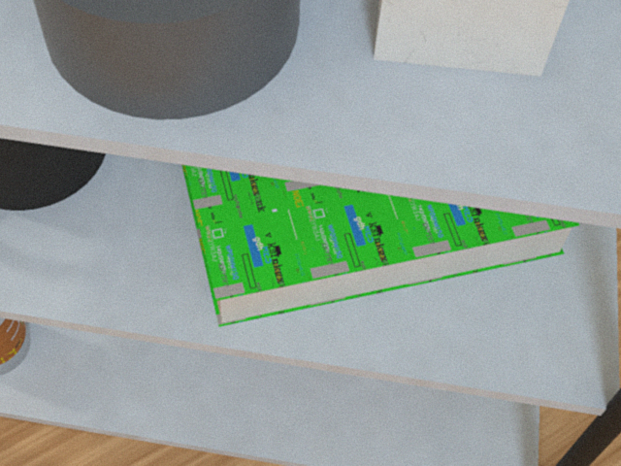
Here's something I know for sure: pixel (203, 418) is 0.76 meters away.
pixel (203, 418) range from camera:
0.76 meters.
